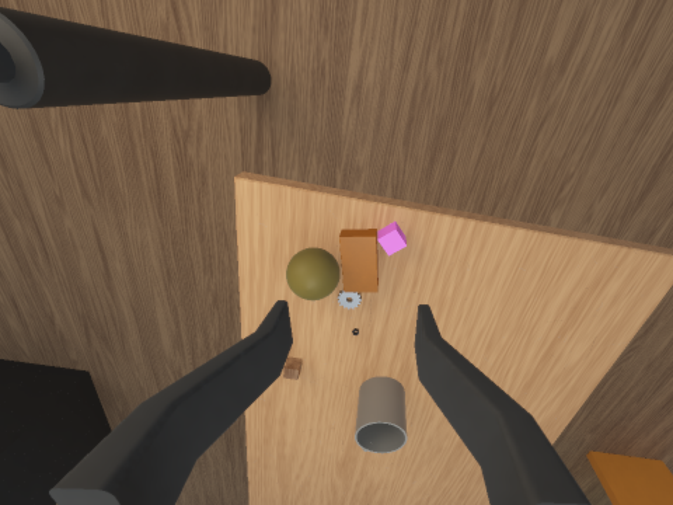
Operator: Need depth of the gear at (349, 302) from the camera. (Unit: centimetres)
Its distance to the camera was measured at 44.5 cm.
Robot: That's given as 44.5 cm.
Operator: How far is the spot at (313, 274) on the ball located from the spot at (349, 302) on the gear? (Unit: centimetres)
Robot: I get 10.2 cm.
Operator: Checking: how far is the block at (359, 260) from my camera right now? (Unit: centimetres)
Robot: The camera is 39 cm from the block at (359, 260).
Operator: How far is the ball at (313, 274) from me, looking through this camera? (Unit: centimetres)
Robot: 36.6 cm.
